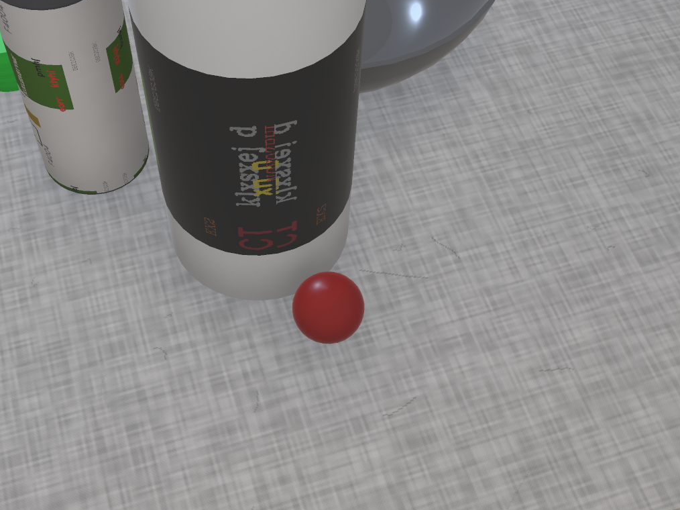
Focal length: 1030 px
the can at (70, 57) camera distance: 43 centimeters
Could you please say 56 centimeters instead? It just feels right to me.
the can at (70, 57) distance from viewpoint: 43 centimeters
